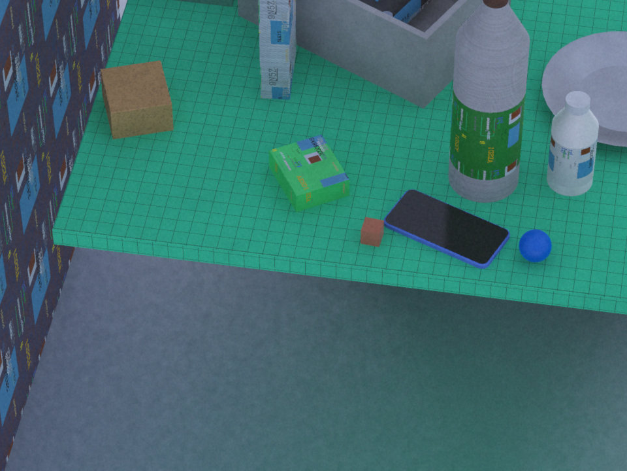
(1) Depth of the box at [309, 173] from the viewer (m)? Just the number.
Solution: 3.09
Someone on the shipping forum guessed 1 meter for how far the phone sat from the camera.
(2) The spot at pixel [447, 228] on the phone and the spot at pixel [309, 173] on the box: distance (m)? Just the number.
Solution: 0.19
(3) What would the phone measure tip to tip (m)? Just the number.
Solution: 0.14
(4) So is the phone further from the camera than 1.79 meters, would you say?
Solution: Yes
